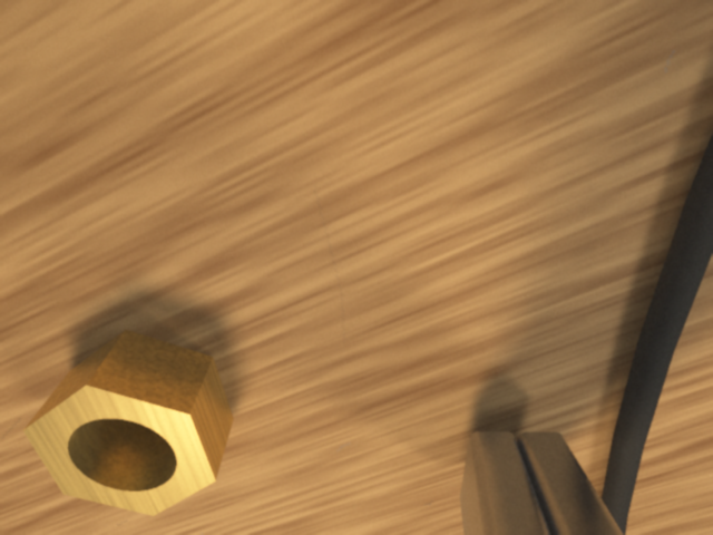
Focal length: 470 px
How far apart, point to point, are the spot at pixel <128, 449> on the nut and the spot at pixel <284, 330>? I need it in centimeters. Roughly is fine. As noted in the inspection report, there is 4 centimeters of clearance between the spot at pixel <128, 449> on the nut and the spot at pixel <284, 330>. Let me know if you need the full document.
4 centimeters.
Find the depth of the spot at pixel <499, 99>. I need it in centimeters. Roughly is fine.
Around 7 centimeters.
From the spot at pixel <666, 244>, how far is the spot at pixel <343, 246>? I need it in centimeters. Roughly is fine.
Around 5 centimeters.
